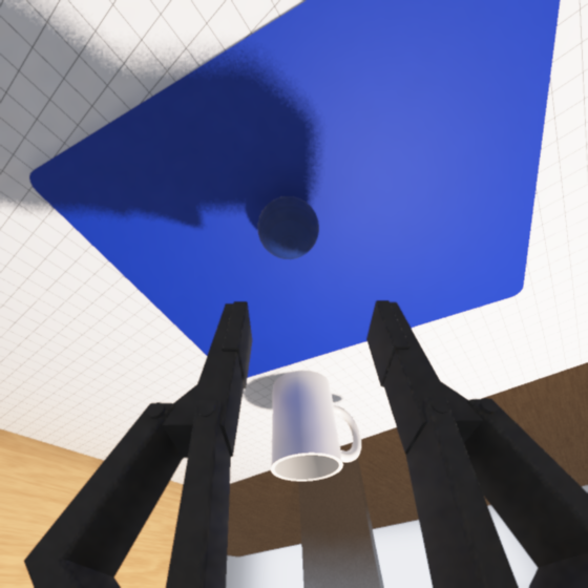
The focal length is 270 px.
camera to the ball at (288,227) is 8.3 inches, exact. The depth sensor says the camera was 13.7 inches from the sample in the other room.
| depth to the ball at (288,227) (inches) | 8.3 |
